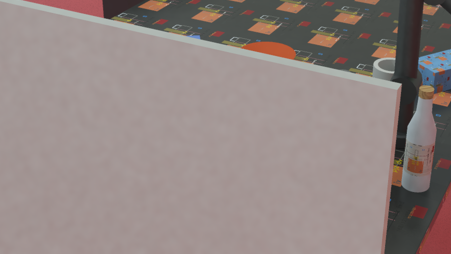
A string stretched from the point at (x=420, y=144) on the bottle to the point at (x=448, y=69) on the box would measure 50 centimeters.
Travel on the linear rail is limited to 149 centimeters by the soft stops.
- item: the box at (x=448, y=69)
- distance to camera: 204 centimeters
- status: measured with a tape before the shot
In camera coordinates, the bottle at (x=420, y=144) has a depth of 159 centimeters.
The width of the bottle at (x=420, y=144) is 6 centimeters.
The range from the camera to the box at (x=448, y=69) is 204 centimeters.
